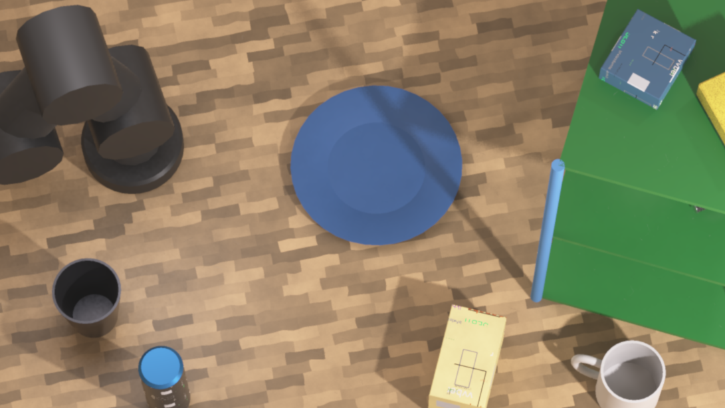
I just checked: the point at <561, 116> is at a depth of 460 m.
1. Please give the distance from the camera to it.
I think there's been a mix-up: it looks like 3.42 m, not 460 m.
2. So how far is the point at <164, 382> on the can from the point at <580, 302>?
0.53 m
